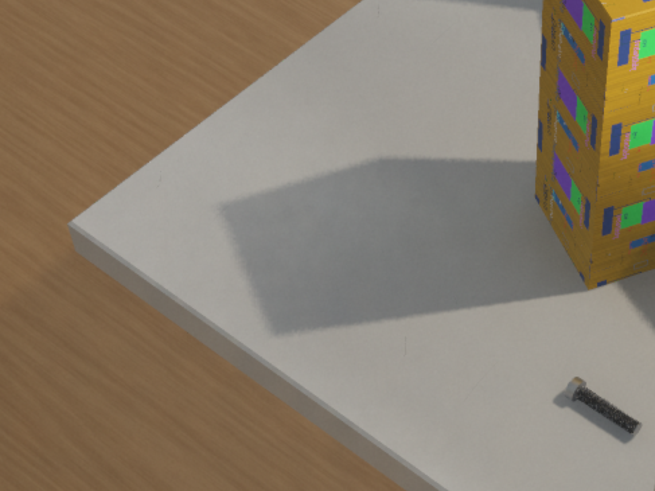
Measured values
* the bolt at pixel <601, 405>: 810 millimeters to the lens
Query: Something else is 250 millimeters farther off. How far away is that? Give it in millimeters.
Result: 1060 millimeters
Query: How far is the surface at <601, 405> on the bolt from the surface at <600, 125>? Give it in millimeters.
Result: about 146 millimeters
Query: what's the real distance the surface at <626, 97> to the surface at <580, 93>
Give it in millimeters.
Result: about 33 millimeters
